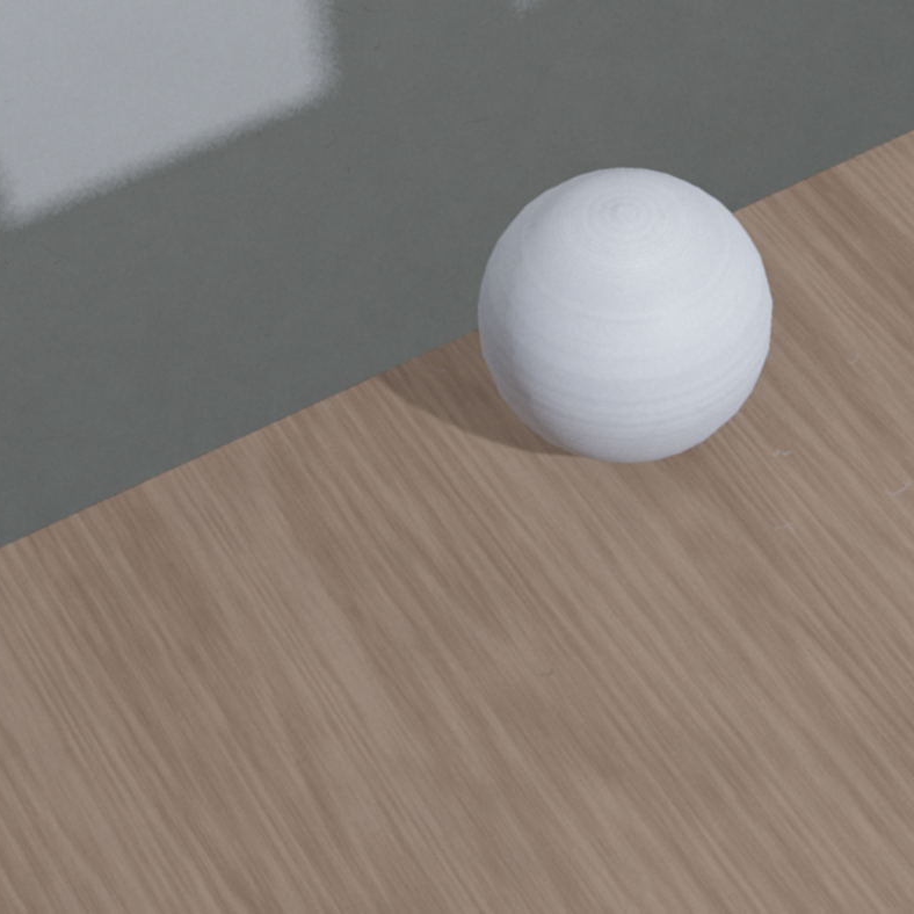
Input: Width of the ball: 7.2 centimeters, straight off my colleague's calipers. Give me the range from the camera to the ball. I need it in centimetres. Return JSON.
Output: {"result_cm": 58.5}
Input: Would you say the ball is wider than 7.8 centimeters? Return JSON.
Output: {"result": false}
